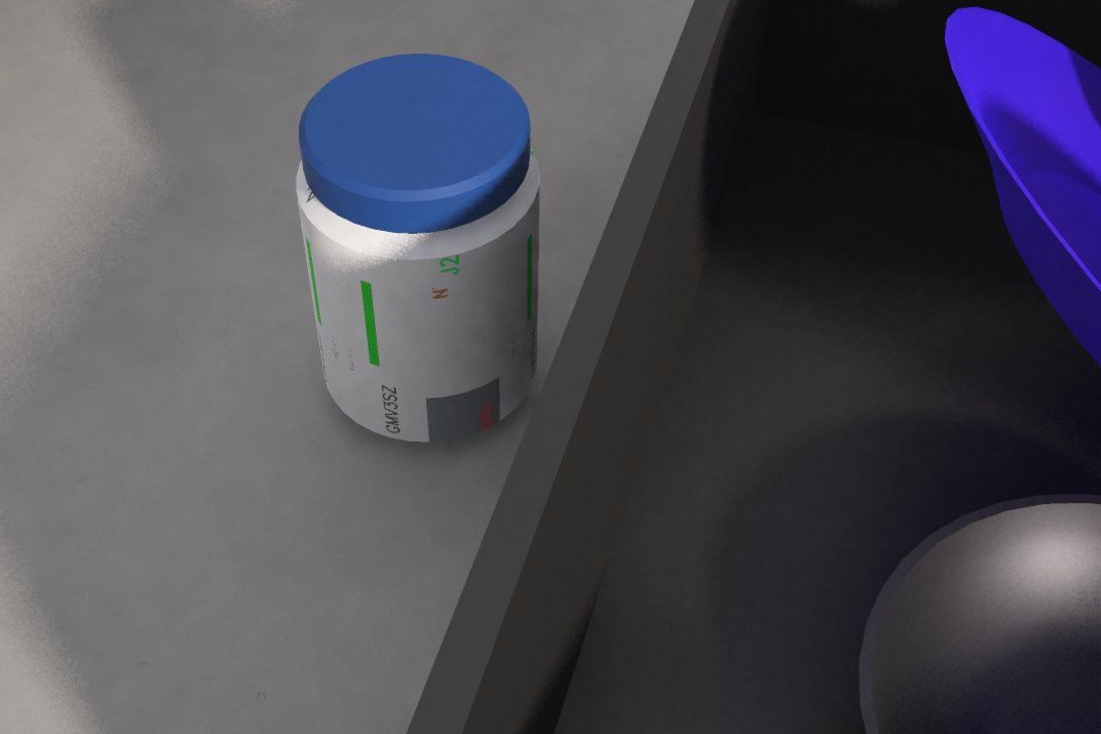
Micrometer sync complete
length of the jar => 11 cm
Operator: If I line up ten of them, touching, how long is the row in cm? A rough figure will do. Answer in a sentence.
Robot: That comes to 110 cm.
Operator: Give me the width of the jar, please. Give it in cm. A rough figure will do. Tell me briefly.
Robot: 6 cm
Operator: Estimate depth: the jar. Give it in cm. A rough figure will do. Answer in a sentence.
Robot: That's 37 cm.
